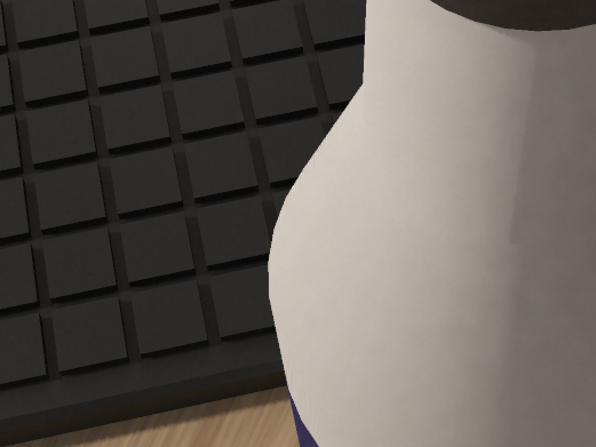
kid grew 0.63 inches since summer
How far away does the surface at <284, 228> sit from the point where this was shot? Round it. around 7 inches
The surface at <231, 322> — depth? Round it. around 12 inches
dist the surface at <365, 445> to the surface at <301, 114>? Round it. around 7 inches
